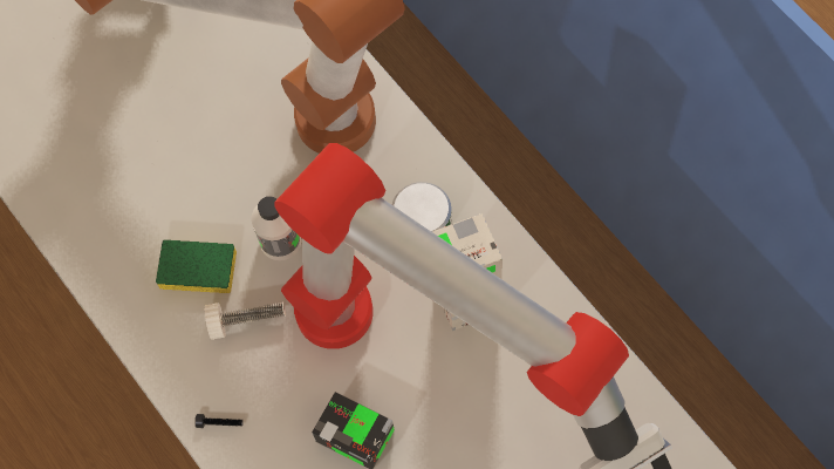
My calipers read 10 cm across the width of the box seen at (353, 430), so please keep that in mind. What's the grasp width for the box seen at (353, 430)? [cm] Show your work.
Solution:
Physical span = 10.0 cm (given)
Answer: 10.0 cm
